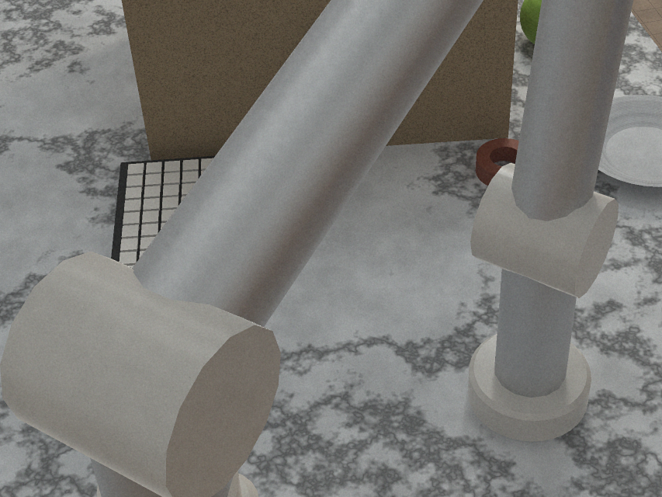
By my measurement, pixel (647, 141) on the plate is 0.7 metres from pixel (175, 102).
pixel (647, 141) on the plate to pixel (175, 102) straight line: 0.7 metres
